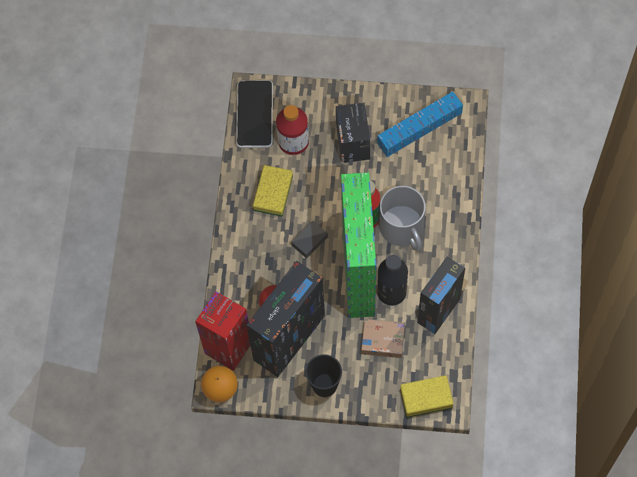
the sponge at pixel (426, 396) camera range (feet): 10.1
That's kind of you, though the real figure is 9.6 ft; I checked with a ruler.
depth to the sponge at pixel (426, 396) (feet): 9.6
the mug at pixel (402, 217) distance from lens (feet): 10.1
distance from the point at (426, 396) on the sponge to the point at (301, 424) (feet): 2.2
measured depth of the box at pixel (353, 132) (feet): 10.1
